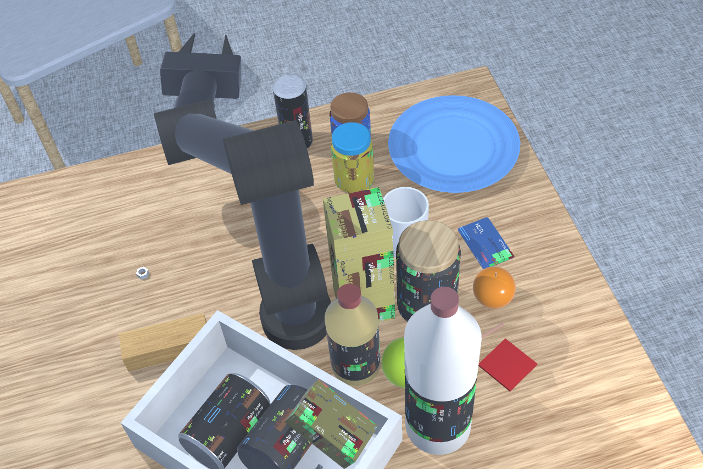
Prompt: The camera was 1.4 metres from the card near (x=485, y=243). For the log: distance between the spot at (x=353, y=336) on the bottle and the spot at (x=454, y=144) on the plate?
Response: approx. 0.482 metres

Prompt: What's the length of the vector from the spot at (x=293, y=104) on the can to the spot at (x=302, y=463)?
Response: approx. 0.557 metres

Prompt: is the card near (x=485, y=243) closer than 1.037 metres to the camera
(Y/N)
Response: N

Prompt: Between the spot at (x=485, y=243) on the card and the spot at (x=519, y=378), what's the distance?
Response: approx. 0.235 metres

